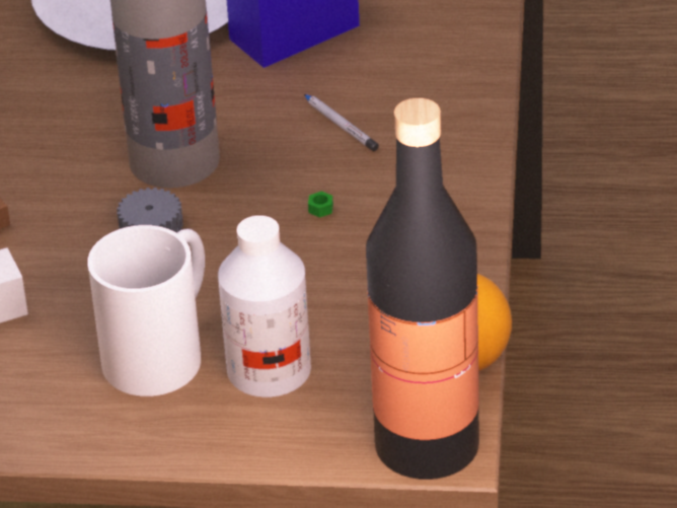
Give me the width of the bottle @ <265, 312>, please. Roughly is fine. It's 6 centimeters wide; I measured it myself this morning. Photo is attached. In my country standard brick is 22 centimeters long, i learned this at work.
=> 6 centimeters wide.
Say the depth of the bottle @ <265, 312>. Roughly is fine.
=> The depth is 184 centimeters.
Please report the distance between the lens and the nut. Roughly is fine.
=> The depth is 205 centimeters.
